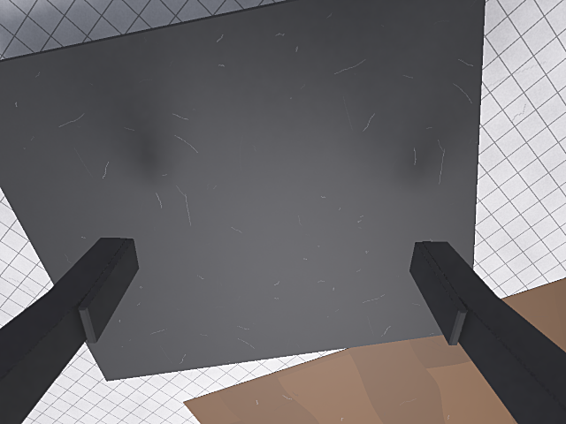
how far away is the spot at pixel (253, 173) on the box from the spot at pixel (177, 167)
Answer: 29 mm
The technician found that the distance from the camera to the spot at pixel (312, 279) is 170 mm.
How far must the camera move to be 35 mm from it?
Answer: 135 mm
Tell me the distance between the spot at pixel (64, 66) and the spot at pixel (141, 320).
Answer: 114 mm
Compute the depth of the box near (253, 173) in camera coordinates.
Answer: 148 mm
